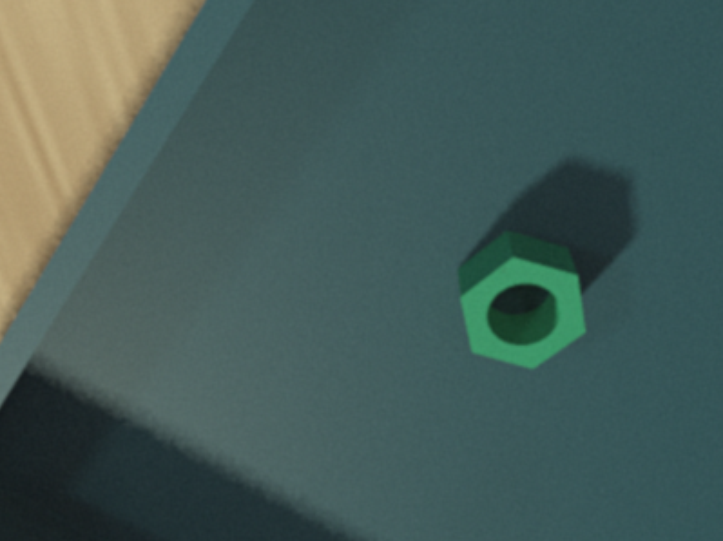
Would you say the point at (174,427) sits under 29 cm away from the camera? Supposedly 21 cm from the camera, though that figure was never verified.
yes

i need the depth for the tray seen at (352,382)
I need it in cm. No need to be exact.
18

